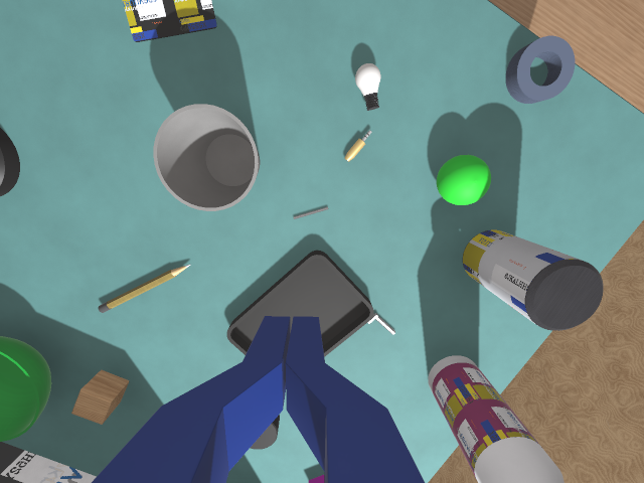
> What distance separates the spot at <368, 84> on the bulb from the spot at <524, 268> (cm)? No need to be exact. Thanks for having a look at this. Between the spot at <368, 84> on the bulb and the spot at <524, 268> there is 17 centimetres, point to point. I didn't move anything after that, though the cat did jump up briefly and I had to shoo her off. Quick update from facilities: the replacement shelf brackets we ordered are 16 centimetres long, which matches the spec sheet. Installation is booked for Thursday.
17
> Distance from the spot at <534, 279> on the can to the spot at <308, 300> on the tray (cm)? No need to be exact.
18
